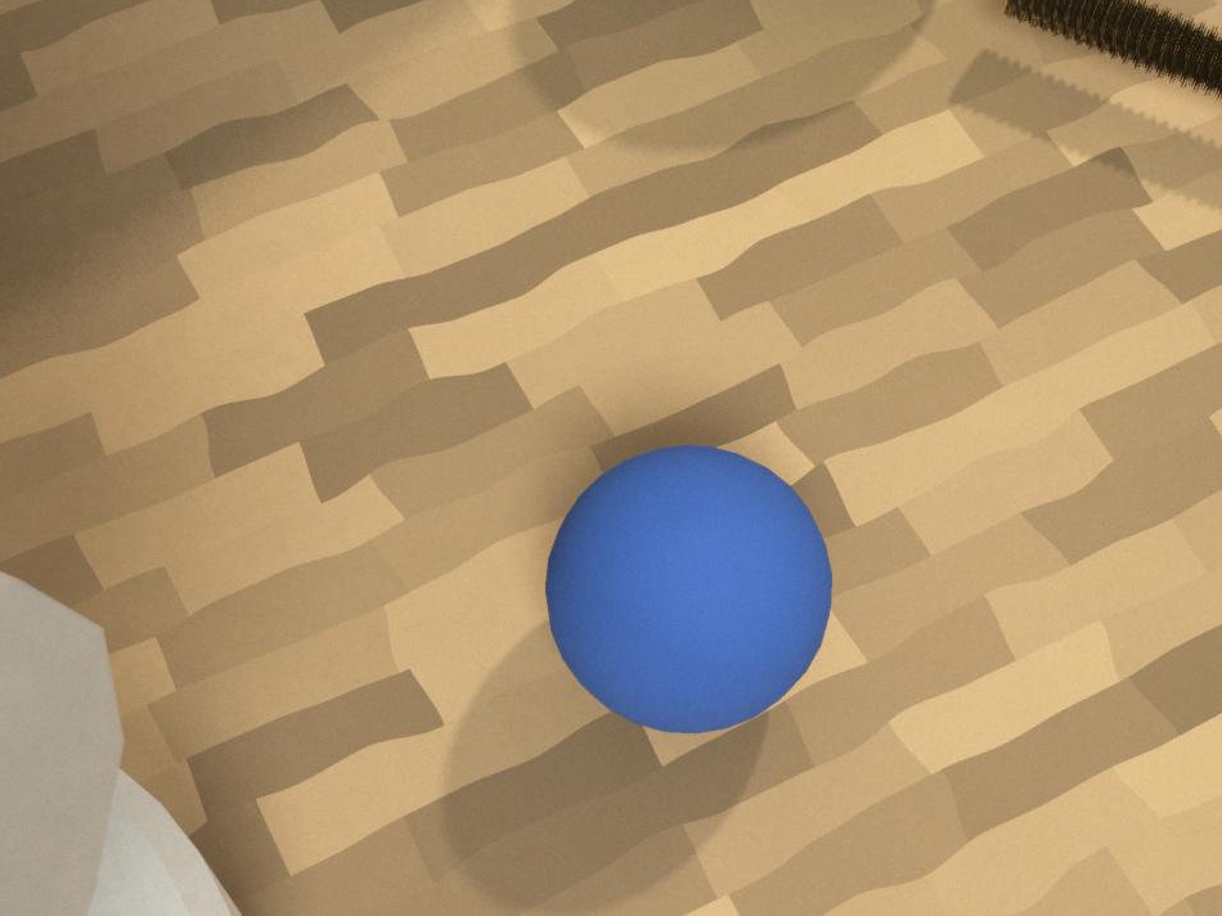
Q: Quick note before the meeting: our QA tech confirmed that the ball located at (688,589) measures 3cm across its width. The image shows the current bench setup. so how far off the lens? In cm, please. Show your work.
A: True size ≈ 3.0 cm (from the question)
Opposite edges: (546, 589), (831, 589)
Size in pixels = 831 − 546 = 285 px
Focal length ≈ 2020 px
Distance = focal length × true size ÷ size in pixels = 2020 × 3.0 ÷ 285 = 21.3 cm
